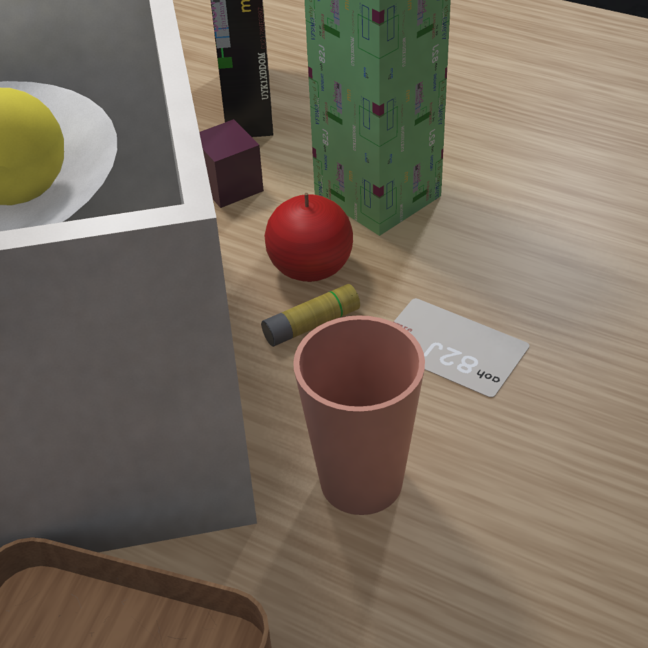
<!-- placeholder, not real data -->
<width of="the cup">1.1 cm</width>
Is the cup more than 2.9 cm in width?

Yes

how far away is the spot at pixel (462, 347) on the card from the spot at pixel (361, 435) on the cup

17.1 cm

